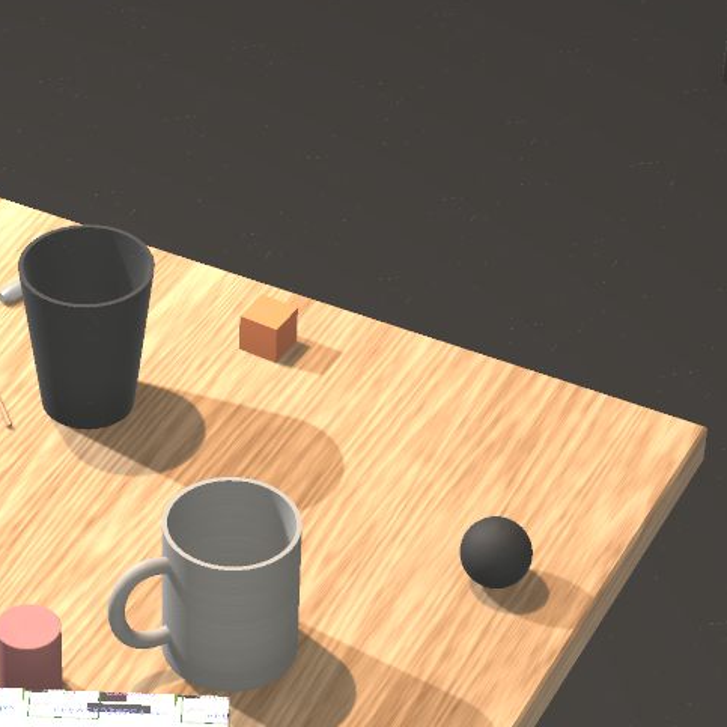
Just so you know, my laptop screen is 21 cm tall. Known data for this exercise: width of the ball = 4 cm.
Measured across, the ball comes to 4 cm.
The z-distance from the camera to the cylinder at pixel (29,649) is 180 cm.
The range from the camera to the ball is 187 cm.
